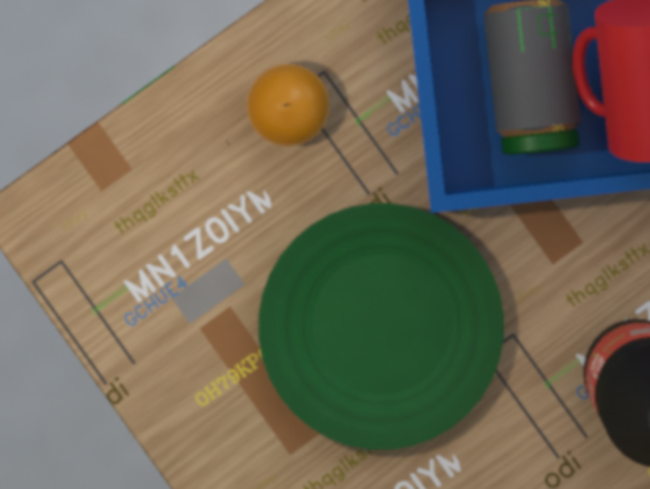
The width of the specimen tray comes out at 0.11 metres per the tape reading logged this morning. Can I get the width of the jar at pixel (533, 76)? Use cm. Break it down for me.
Distance: about 186.1 cm
Edges: (492, 80), (571, 72)
Size in pixels = sqrt((571 - 492)^2 + (80 - 72)^2) = 79 px
Focal length: about 2330 px
Real size = distance * size in pixels / focal length = 186.1 * 79 / 2330 = 6.3 cm
